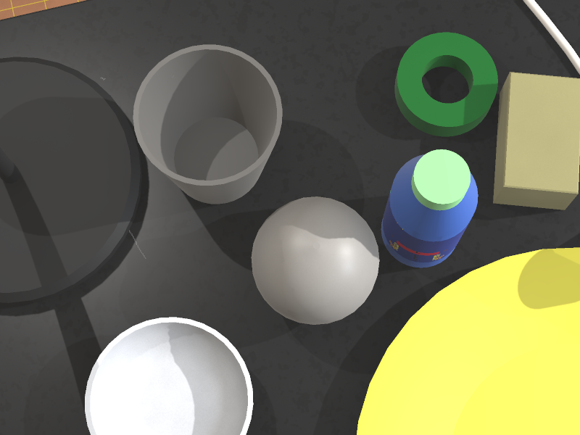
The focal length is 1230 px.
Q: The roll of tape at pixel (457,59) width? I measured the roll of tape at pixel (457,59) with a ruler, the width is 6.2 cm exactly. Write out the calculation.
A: Actual size ≈ 6.2 cm, as given
So the width is 6.2 cm.
